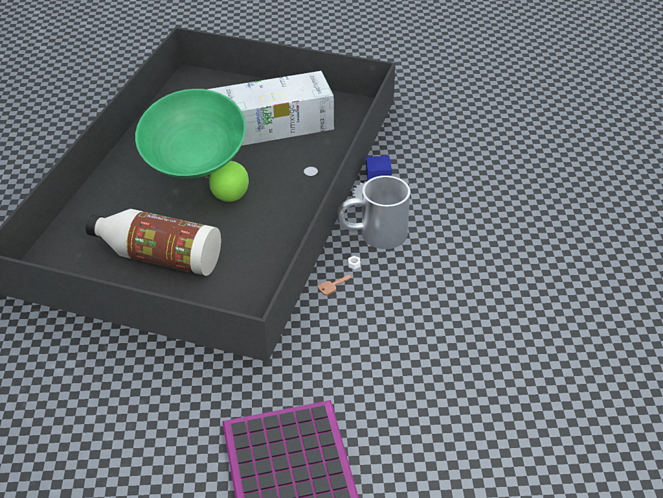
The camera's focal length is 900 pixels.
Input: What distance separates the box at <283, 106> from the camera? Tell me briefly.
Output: Roughly 1.42 m from the viewpoint.
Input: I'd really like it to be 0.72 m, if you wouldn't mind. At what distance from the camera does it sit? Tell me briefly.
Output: It's 1.42 m away.
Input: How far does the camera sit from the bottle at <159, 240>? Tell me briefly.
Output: About 1.2 m from the camera.
